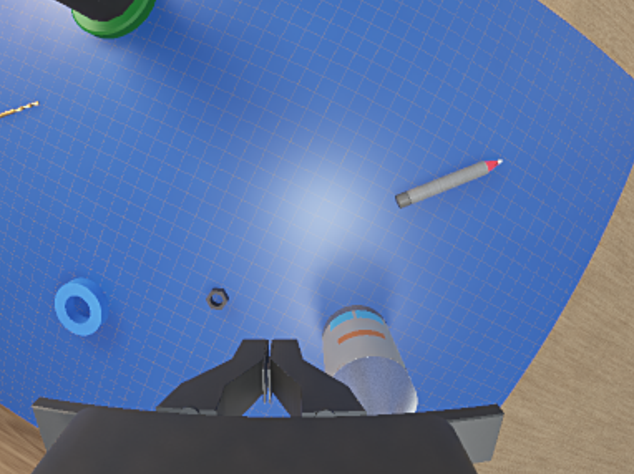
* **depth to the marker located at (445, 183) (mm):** 379
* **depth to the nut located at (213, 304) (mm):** 404
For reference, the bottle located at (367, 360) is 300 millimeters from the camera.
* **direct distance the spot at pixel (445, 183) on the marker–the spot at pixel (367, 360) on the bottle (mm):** 180
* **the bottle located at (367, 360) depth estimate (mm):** 300
